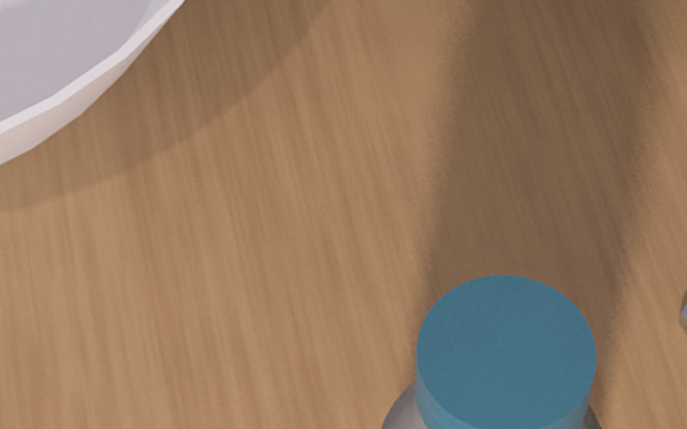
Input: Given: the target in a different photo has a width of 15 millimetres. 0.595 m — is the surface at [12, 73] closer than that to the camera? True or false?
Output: True.
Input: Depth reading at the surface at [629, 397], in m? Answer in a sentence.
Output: In camera coordinates, the surface at [629, 397] has a depth of 0.45 m.
